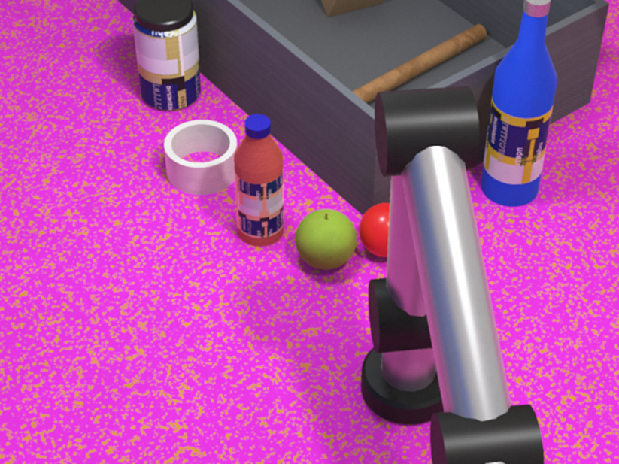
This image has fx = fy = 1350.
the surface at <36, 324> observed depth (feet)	5.3
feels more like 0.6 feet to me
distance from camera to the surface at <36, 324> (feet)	5.3
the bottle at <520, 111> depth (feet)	5.4
